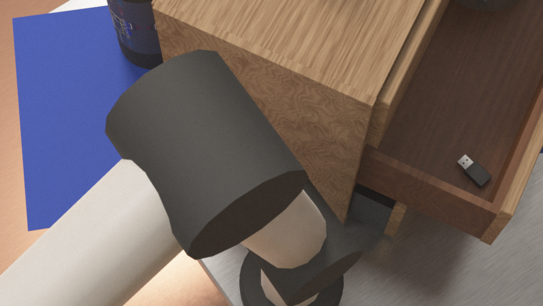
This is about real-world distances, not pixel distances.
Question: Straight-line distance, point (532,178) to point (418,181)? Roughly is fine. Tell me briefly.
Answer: ~26 cm

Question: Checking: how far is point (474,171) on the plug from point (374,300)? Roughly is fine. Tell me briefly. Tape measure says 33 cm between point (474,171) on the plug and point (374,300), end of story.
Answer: It comes to 33 cm.

